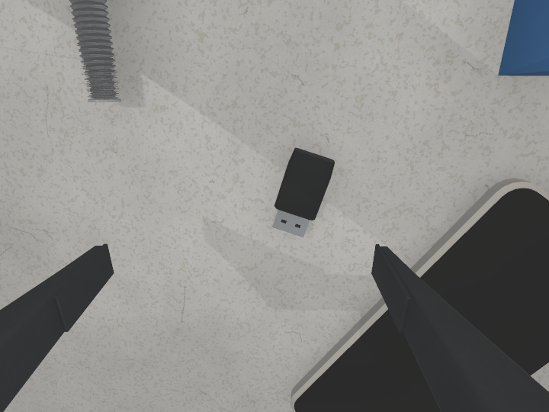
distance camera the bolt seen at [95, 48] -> 11.4 centimetres
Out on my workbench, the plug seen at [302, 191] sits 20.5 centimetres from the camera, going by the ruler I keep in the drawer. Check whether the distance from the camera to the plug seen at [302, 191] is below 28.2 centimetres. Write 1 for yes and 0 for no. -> 1
